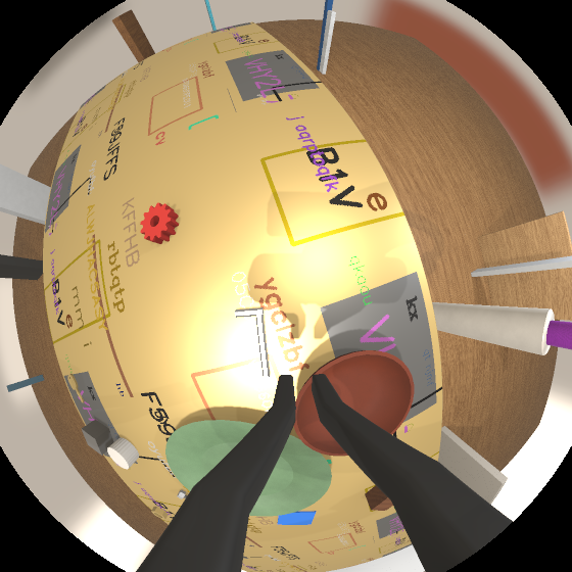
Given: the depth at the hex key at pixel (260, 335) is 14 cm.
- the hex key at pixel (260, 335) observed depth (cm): 14
